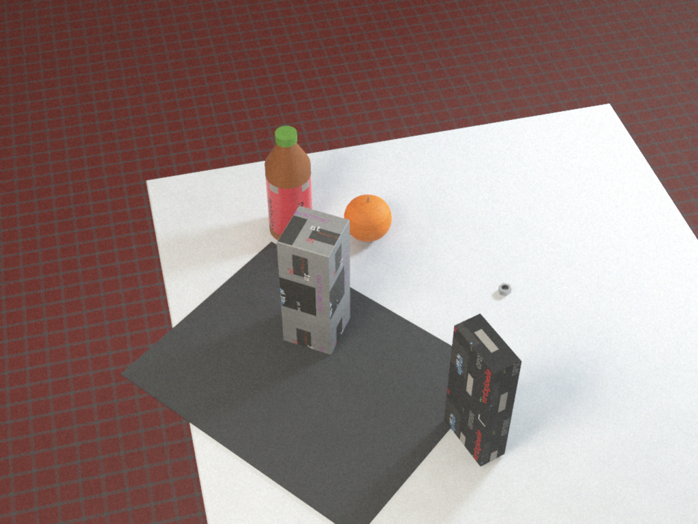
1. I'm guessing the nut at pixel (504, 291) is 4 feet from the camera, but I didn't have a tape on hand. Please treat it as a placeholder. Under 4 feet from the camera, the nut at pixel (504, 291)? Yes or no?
no
